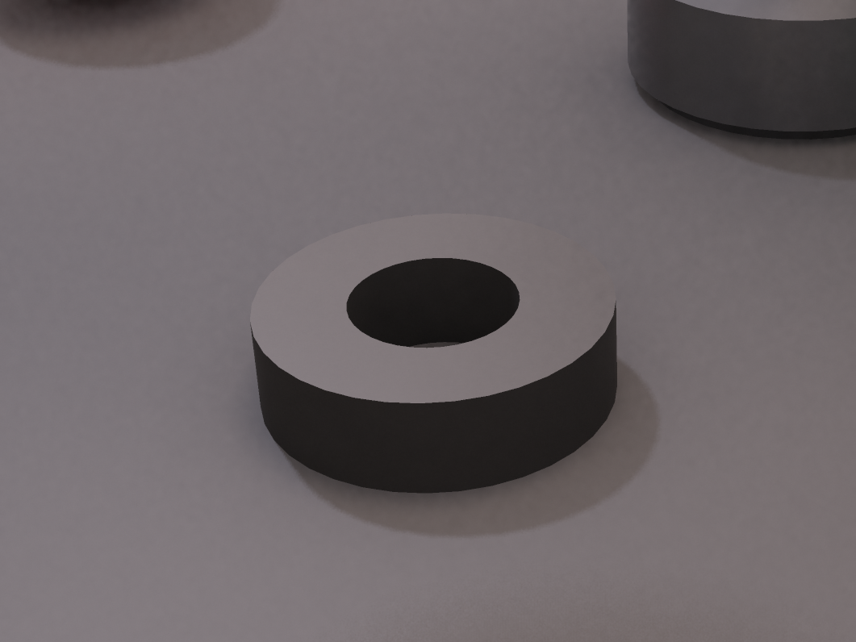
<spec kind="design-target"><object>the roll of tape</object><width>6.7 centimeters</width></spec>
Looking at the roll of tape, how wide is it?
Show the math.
Depth ≈ 37.3 cm
Opposite edges: (256, 364), (616, 342)
Size in pixels = √((616 - 256)² + (364 - 342)²) = 361 px
Focal length ≈ 2070 px
Actual size = depth × size in pixels / focal length = 37.3 × 361 / 2070 = 6.5 cm
